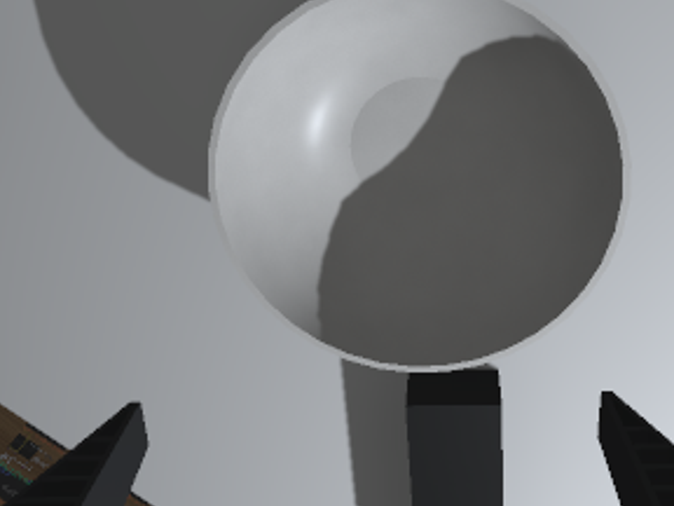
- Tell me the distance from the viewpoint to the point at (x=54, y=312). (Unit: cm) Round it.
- 42 centimetres
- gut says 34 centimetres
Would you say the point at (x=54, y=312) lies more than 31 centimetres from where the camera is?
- yes
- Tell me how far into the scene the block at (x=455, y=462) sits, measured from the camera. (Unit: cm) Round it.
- 39 centimetres
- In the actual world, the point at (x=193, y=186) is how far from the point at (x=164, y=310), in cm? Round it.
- 7 centimetres
